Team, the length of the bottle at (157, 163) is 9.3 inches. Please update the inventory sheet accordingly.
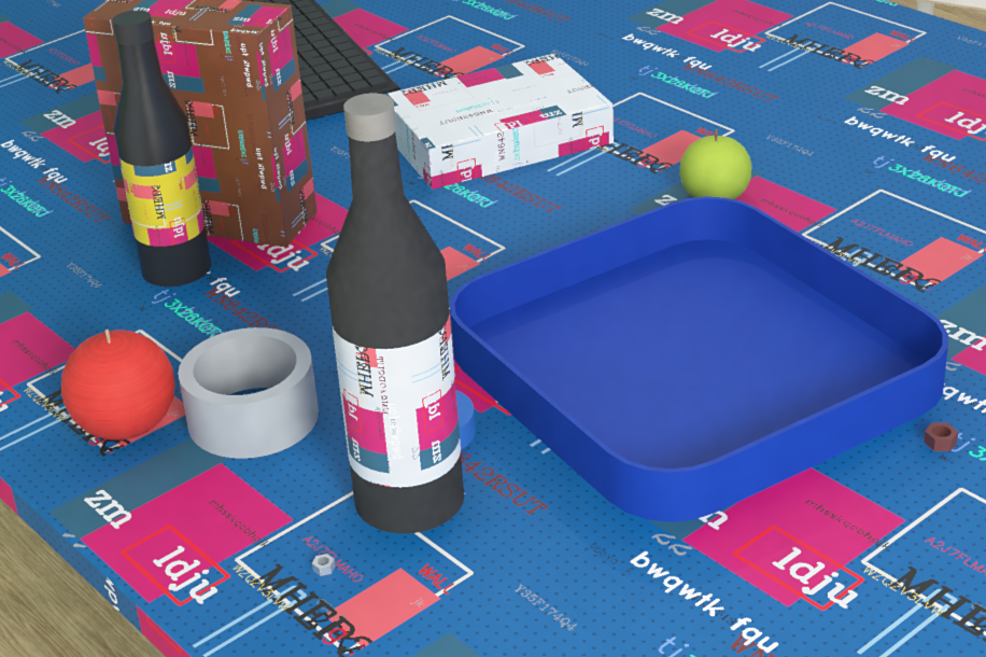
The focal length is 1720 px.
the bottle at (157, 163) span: 9.3 inches.
